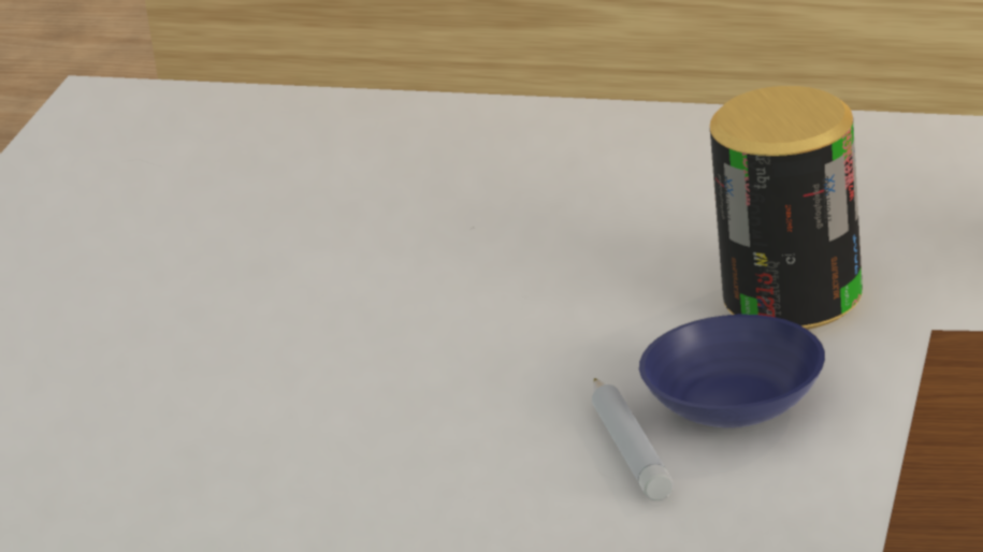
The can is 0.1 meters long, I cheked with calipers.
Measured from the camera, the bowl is 1.5 meters away.
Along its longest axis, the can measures 0.1 meters.
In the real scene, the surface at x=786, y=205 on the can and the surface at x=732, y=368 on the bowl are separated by 0.07 meters, point to point.
